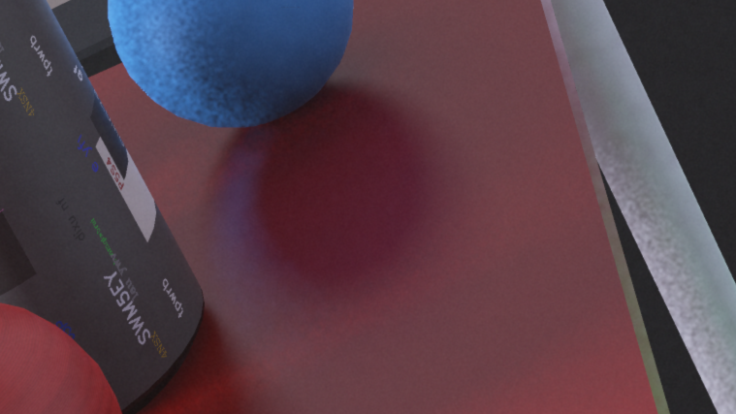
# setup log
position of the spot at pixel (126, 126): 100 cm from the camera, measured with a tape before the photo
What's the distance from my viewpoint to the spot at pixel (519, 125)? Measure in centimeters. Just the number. 91.4
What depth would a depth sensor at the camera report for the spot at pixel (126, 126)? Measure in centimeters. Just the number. 100
